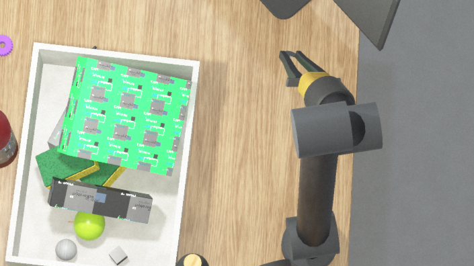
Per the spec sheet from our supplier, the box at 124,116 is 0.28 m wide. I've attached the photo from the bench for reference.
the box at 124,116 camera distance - 5.07 m
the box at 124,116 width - 0.28 m
